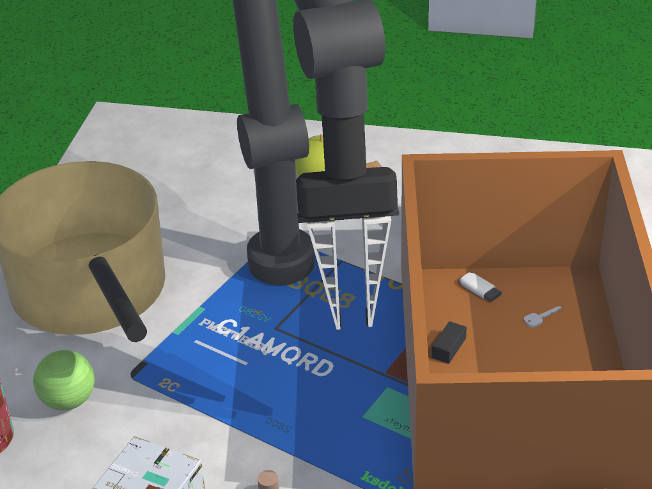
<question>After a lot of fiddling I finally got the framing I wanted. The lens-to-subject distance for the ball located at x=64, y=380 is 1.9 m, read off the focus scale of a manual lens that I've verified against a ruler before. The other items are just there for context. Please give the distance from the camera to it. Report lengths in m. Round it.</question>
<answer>1.9 m.</answer>
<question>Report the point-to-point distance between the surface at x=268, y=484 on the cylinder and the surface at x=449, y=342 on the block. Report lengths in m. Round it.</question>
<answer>Roughly 0.4 m.</answer>
